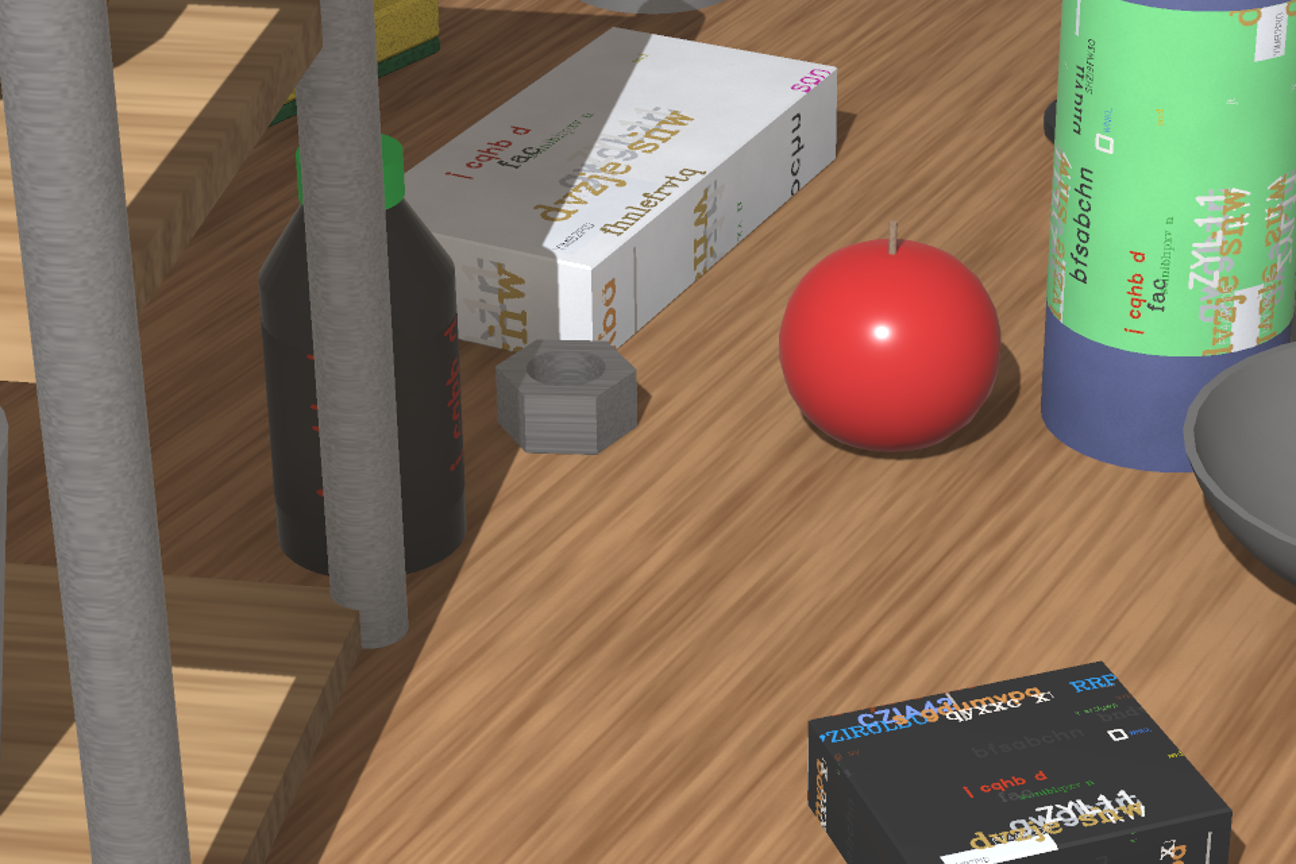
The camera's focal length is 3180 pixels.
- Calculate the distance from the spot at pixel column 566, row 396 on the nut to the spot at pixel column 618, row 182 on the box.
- 0.124 m
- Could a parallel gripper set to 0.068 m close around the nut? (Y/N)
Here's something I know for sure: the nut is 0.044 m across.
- Y
